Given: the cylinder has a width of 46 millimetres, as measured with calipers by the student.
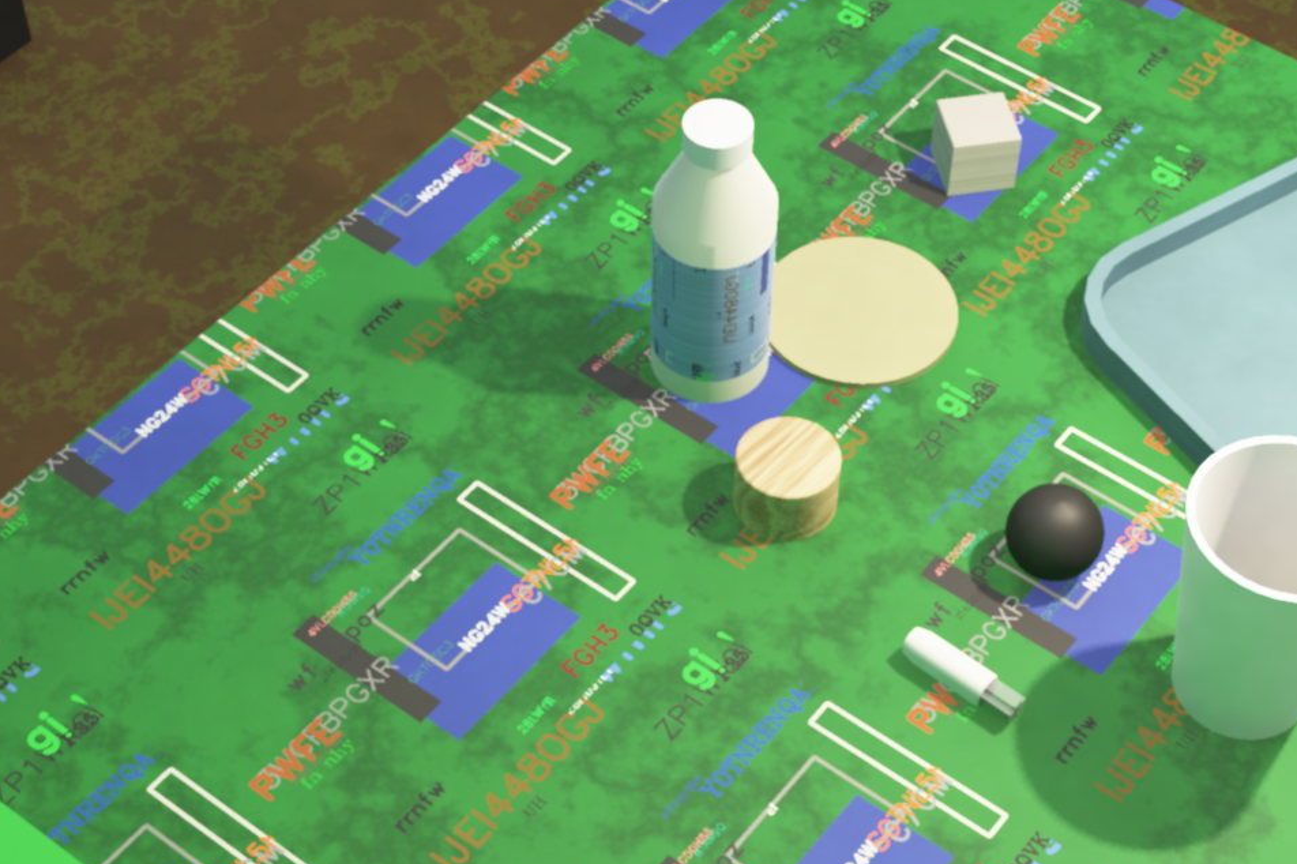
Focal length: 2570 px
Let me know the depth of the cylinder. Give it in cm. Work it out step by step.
Actual span = 4.6 cm (from the question)
Endpoints: (734, 474), (838, 483)
Apparent span = √((838 − 734)² + (483 − 474)²) = 104 px
Depth = focal length × actual span ÷ apparent span = 2570 × 4.6 ÷ 104 = 113.7 cm
